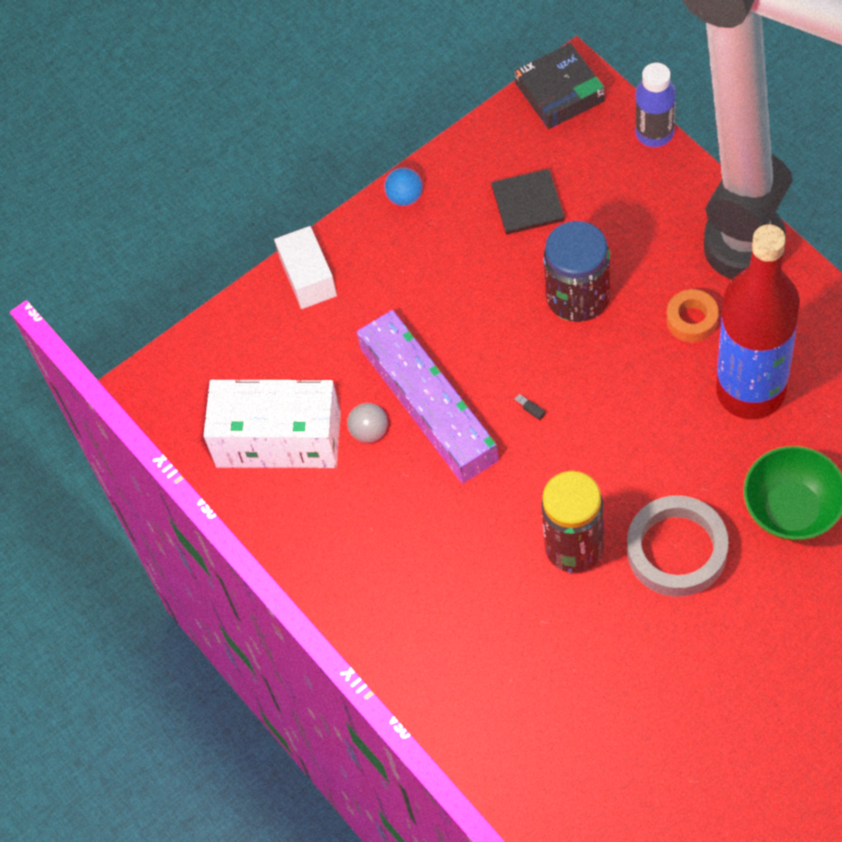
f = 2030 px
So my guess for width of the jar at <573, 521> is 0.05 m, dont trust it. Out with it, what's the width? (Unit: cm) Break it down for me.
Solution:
Distance from the camera ~ 200.8 cm
Opposite edges: (542, 522), (602, 521)
Span in pixels = sqrt((602 - 542)**2 + (522 - 521)**2) = 60 px
Actual span = distance from the camera * span in pixels / focal length = 200.8 * 60 / 2030 = 5.9 cm
